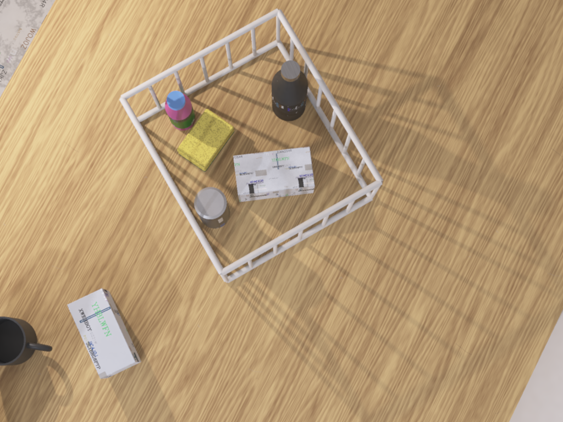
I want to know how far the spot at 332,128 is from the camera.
1.83 m
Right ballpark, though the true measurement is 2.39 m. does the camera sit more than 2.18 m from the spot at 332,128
yep
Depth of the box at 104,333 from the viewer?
2.26 m
